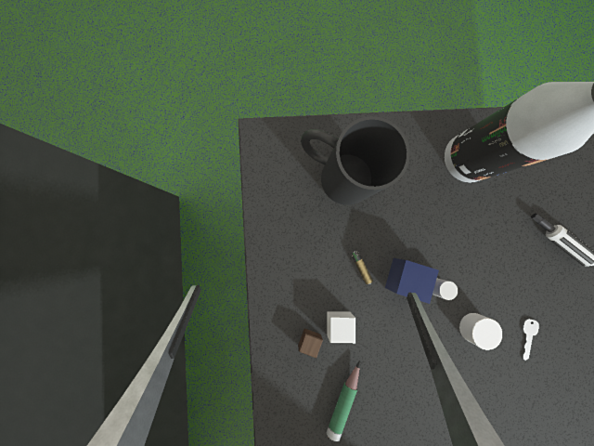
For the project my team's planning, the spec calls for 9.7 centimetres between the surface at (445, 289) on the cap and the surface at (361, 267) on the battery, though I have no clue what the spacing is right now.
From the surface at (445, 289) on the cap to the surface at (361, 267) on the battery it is 10.2 centimetres.
